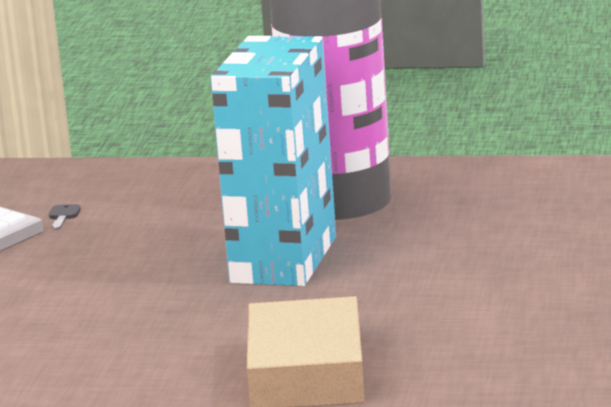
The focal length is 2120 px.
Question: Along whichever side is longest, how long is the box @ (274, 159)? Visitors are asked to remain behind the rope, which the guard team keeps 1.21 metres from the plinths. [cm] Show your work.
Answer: Distance ≈ 161.2 cm
Endpoints: (265, 36), (282, 284)
Apparent size = √((282 − 265)² + (284 − 36)²) = 249 px
True size = distance × apparent size ÷ focal length = 161.2 × 249 ÷ 2120 = 18.9 cm
